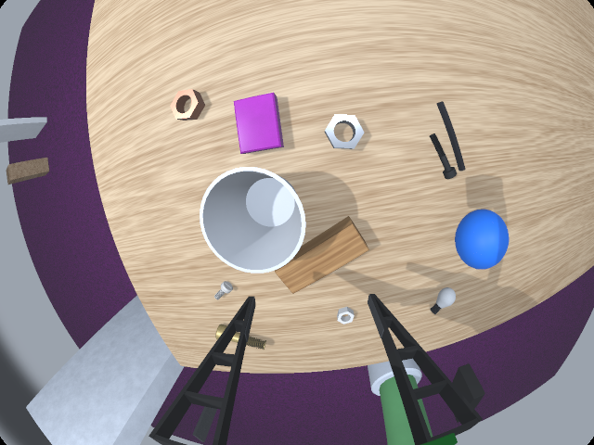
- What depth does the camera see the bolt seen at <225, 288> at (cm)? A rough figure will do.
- 26 cm.
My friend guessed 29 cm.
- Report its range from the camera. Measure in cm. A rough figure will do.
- 26 cm or so.
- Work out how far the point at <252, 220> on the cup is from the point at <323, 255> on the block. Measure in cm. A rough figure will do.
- ~8 cm
